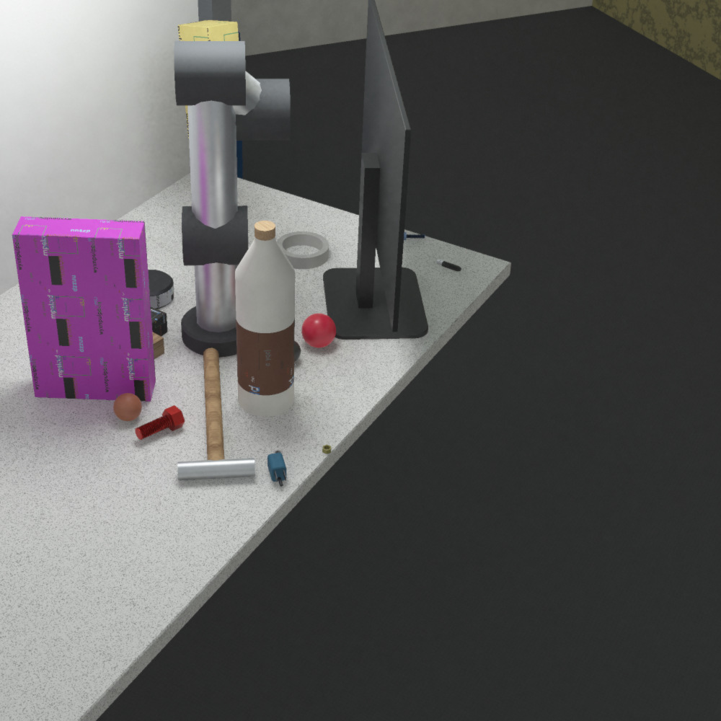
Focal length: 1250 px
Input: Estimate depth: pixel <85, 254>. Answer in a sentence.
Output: I'd say 180 cm.
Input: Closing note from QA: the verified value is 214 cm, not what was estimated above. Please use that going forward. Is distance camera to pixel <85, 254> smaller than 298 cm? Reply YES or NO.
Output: YES
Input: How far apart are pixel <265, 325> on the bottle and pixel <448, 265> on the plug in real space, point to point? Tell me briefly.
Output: Straight line: 68 cm.
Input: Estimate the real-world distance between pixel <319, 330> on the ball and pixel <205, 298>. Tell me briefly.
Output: 23 cm
